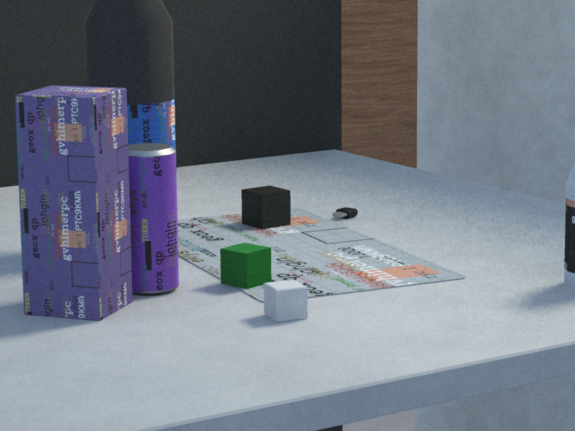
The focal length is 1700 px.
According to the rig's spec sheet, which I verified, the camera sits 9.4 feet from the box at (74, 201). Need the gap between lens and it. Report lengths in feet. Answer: 9.4 feet
